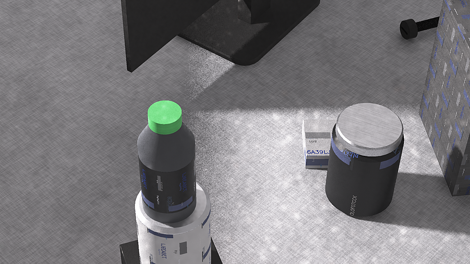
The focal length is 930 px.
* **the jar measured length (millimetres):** 147
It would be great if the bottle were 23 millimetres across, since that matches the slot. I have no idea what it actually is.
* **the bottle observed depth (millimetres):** 834
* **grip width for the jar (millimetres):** 87
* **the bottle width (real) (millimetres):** 52
